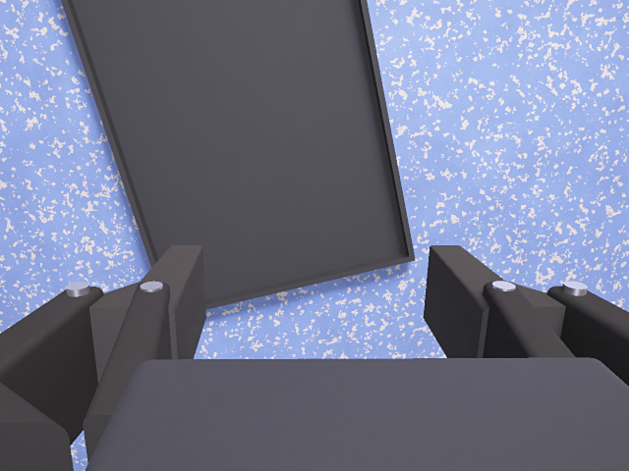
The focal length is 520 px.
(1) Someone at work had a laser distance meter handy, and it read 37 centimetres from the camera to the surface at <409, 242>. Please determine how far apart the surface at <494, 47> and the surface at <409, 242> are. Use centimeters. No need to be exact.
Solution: 14 centimetres.
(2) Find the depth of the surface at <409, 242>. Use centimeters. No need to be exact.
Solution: 37 centimetres.
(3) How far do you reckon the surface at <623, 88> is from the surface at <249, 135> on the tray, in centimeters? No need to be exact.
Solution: 26 centimetres.
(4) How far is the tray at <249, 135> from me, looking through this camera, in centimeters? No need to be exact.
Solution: 35 centimetres.
